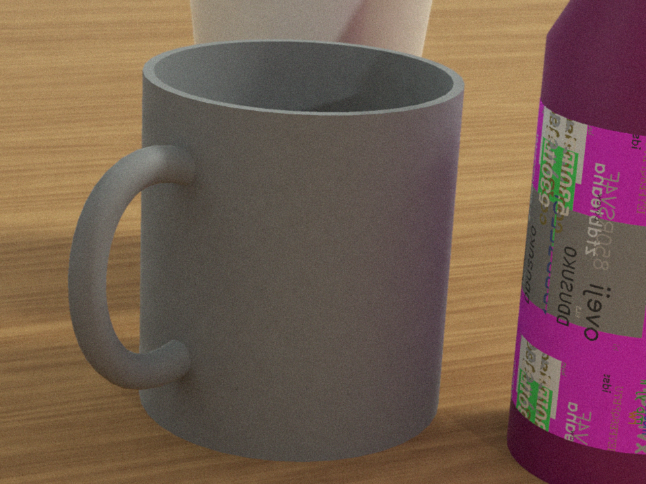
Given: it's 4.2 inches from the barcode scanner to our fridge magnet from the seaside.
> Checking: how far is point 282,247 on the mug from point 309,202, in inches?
0.6
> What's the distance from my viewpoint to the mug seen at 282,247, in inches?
16
